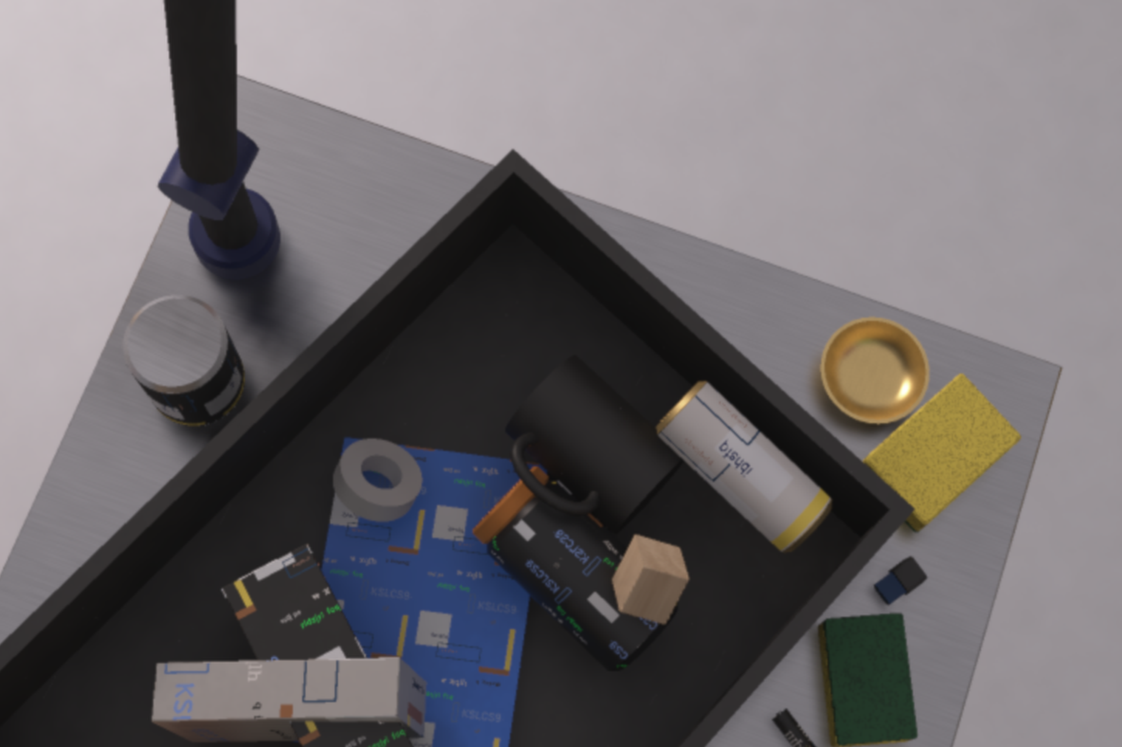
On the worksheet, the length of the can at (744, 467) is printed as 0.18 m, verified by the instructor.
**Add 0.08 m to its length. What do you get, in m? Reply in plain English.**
That would be 0.26 m.

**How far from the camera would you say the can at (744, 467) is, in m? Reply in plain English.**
The distance from the camera to the can at (744, 467) is 1.86 m.

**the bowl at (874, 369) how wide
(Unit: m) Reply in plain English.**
Measured across, the bowl at (874, 369) comes to 0.11 m.

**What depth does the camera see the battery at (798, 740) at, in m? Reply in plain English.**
The camera sees the battery at (798, 740) at a depth of 1.93 m.

